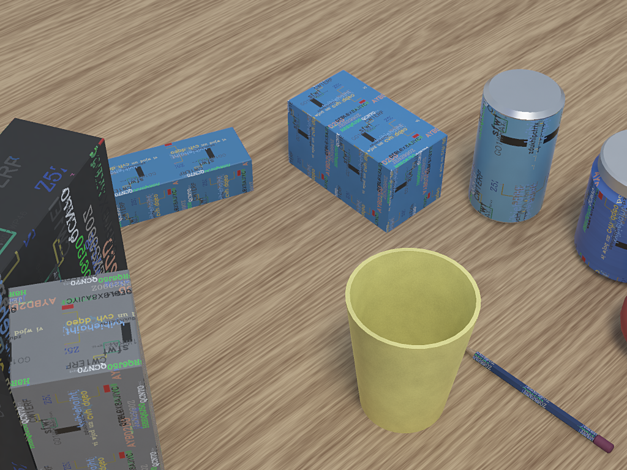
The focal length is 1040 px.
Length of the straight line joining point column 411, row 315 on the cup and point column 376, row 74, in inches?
14.7 inches
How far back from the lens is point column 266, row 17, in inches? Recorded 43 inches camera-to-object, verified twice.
43 inches
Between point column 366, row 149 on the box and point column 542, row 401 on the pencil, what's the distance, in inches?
9.5 inches
